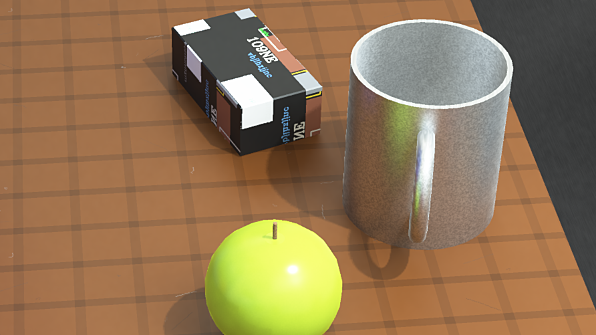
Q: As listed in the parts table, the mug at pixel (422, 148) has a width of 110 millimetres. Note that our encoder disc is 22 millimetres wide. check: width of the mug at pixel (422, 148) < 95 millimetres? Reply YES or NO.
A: NO
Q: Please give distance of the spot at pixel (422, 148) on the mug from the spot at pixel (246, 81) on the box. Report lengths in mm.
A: 213 millimetres
